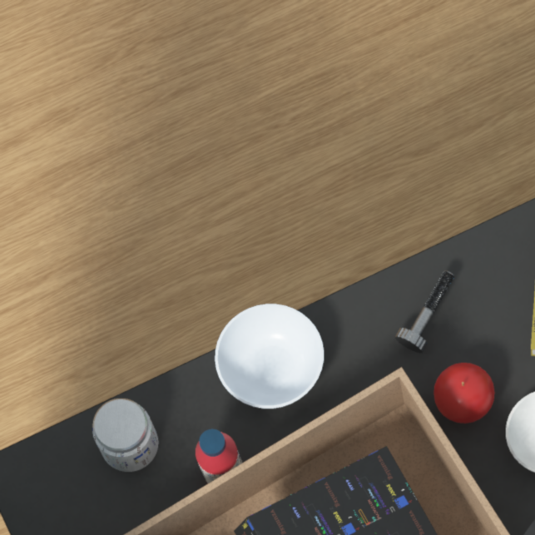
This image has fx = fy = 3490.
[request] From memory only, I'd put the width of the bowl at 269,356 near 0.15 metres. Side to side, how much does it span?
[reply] 0.13 metres
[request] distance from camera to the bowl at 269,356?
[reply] 4.23 metres
